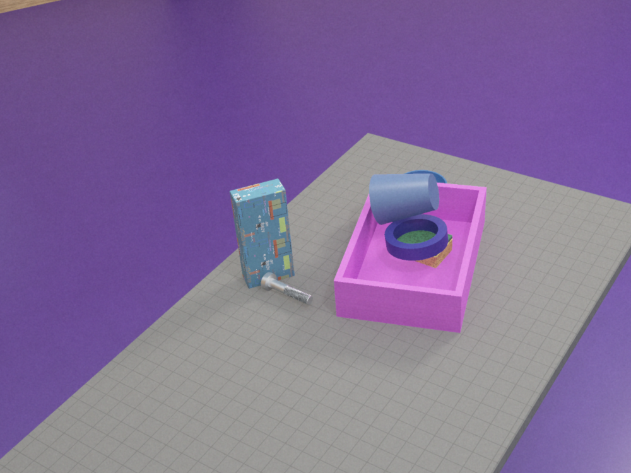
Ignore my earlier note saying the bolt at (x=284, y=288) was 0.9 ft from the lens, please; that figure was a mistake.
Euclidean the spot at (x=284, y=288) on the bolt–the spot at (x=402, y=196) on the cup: 0.8 ft
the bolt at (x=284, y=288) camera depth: 4.9 ft
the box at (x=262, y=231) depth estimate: 4.9 ft
